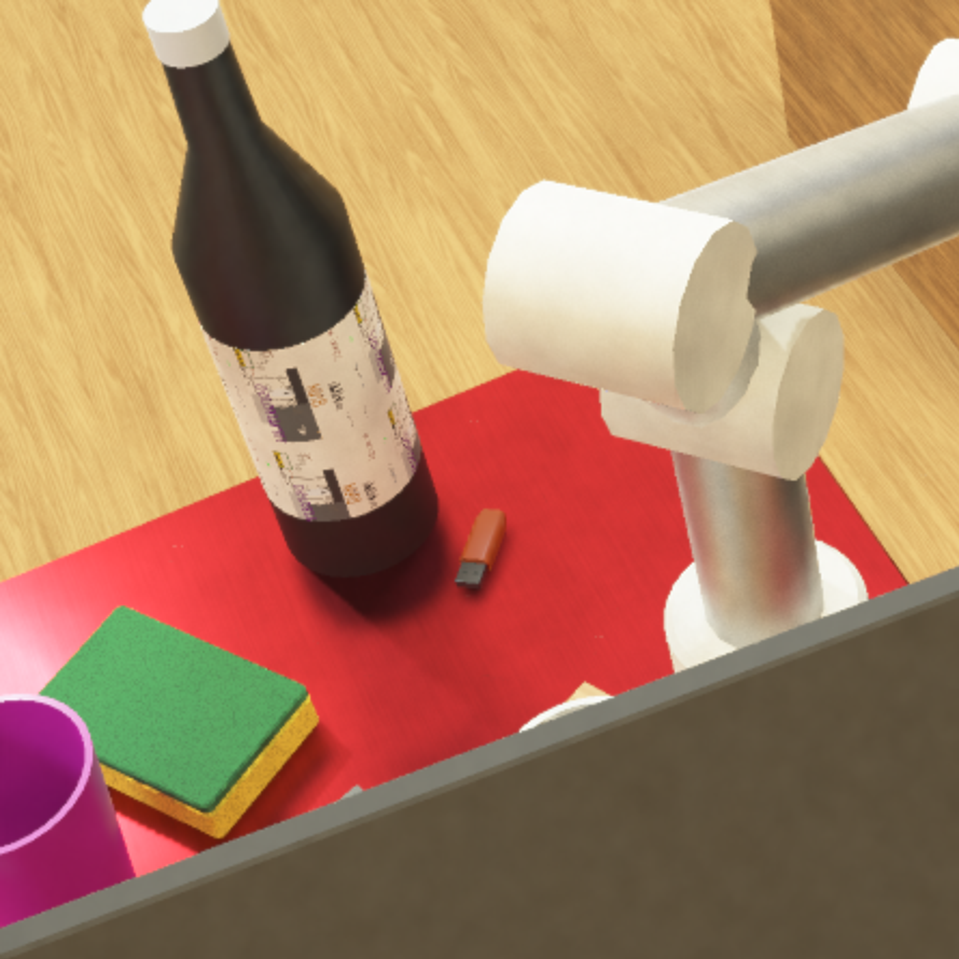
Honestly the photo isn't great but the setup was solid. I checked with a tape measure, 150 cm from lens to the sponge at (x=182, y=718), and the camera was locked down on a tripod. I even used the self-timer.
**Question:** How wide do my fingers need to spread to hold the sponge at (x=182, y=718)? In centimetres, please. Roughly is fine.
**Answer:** About 11 cm.

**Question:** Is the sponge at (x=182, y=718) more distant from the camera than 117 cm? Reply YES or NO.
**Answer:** YES.

